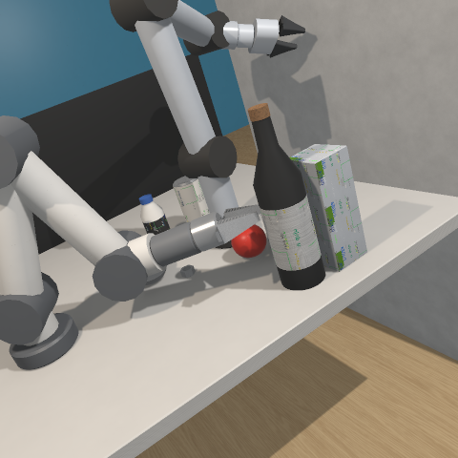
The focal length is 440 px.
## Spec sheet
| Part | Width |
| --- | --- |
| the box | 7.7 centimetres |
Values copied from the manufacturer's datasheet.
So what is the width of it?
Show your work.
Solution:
True size = 7.7 cm (as stated)
So the width is 7.7 cm.
